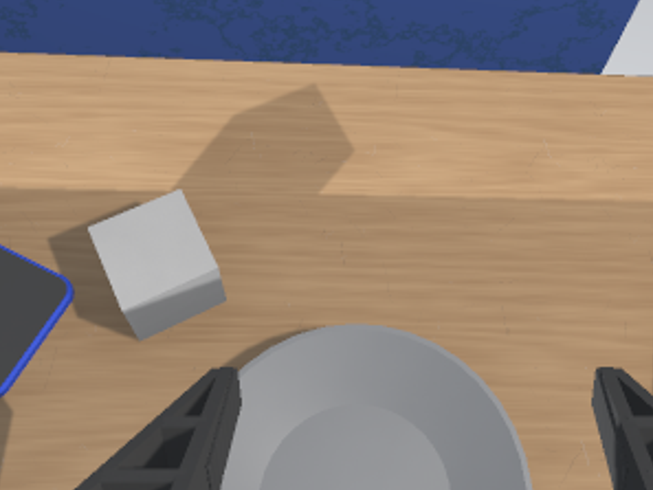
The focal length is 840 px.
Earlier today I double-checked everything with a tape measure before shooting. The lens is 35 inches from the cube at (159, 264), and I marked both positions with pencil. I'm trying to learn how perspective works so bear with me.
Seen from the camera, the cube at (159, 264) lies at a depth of 35 inches.
